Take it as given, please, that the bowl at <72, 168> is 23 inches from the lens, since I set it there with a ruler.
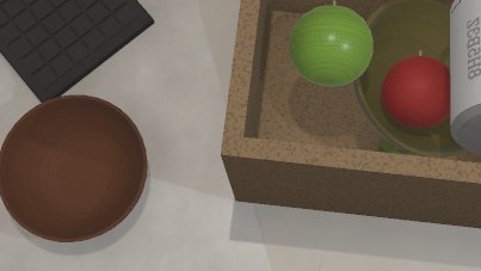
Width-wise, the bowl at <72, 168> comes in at 4 inches.
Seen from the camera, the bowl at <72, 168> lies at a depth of 23 inches.
